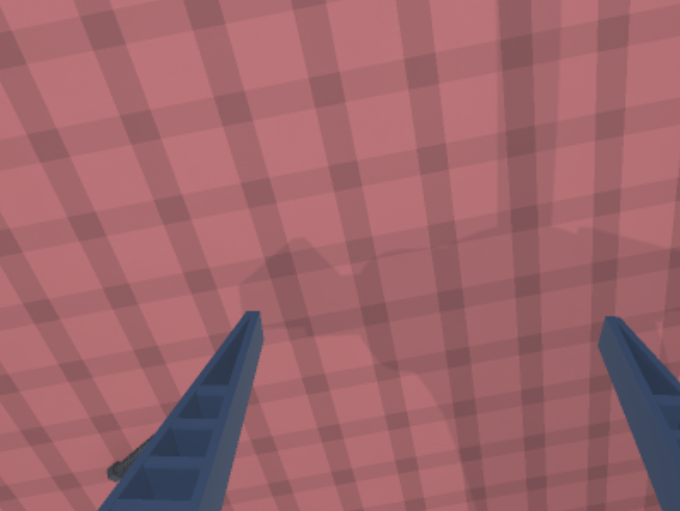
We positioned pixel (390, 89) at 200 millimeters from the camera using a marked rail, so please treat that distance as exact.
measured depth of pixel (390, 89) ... 200 millimeters
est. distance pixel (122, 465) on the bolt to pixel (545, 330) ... 204 millimeters
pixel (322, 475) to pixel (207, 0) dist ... 226 millimeters
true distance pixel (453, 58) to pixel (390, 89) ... 23 millimeters
